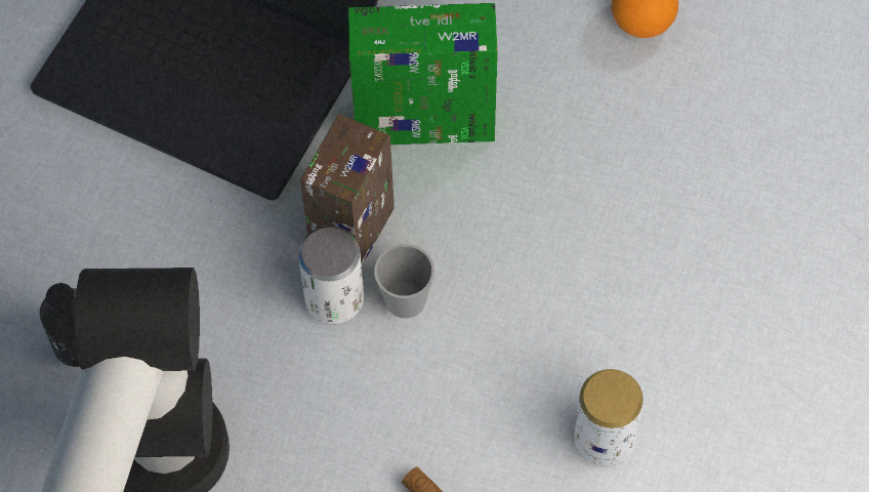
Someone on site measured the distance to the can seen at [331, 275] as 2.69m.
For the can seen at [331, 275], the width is 0.07m.
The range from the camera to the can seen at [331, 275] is 2.69m.
